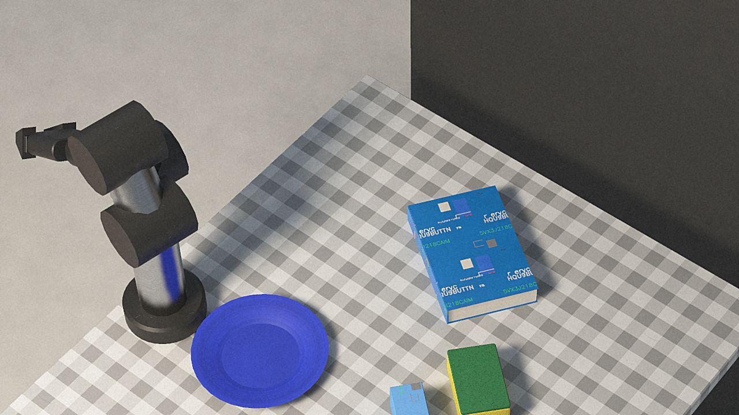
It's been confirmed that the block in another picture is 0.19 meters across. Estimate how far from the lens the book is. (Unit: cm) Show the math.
Actual size ≈ 13.5 cm
Endpoints: (427, 270), (517, 237)
Apparent size = sqrt((517 - 427)^2 + (270 - 237)^2) = 96 px
Focal length ≈ 1830 px
Depth = focal length * actual size / apparent size = 1830 * 13.5 / 96 = 257.3 cm
